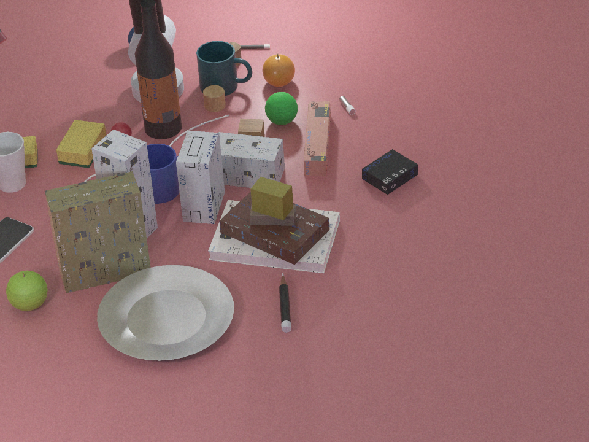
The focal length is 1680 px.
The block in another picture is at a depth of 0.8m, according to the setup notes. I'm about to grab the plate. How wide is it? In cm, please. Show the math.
Depth ≈ 297.6 cm
Opposite edges: (97, 312), (233, 312)
Size in the image = 233 - 97 = 136 px
Physical size = depth * size in the image / focal length = 297.6 * 136 / 1680 = 24.1 cm
